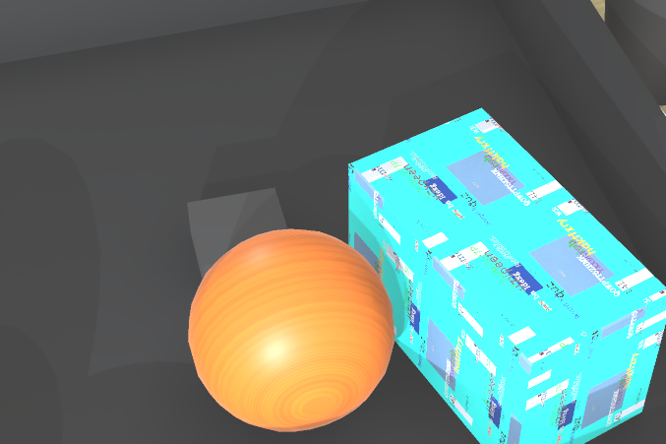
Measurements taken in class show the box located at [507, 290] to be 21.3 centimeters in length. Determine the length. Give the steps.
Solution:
Real size = 21.3 cm (as stated)
No estimate is needed, so the answer is 21.3 cm.
